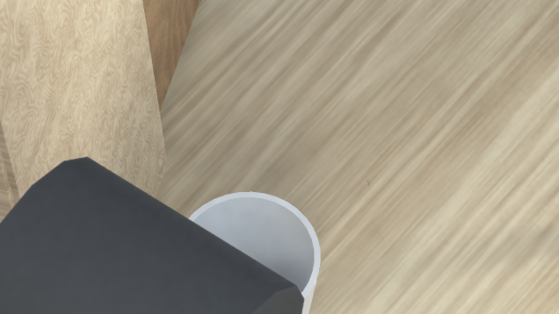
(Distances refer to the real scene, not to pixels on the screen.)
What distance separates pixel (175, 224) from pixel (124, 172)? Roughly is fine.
38 cm

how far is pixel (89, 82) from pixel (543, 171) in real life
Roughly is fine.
30 cm

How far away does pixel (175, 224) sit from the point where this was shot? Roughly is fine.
105 cm

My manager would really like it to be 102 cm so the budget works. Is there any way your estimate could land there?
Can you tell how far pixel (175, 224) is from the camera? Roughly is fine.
105 cm

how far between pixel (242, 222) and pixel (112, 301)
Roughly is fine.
42 cm

